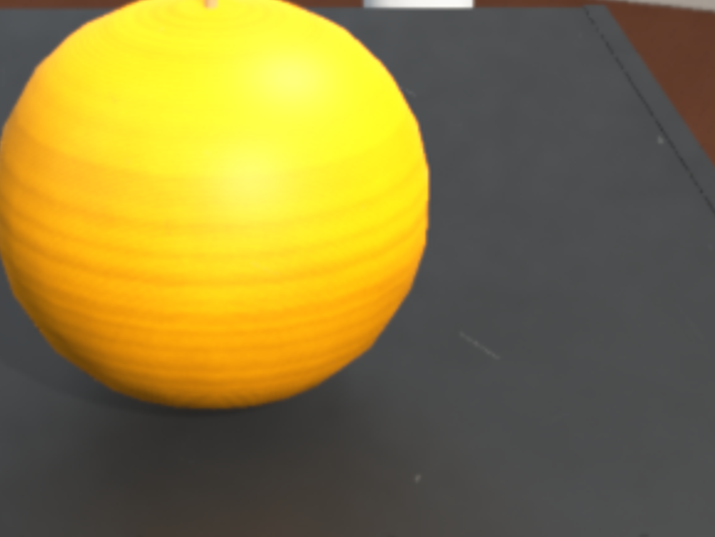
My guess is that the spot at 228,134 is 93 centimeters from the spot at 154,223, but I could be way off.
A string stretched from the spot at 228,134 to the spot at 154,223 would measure 2 centimeters.
